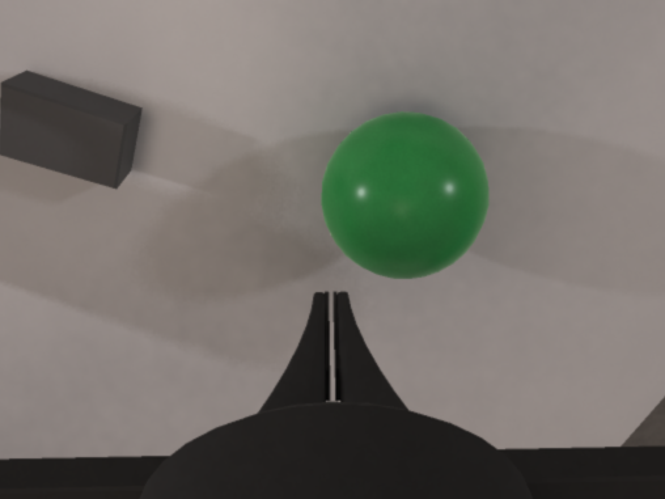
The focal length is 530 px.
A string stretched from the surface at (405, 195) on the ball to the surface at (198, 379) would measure 182 mm.
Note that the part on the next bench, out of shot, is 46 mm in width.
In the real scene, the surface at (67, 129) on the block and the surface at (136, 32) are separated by 46 mm, point to point.
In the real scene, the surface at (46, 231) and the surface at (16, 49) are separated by 82 mm, point to point.
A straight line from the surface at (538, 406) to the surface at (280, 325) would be 165 mm long.
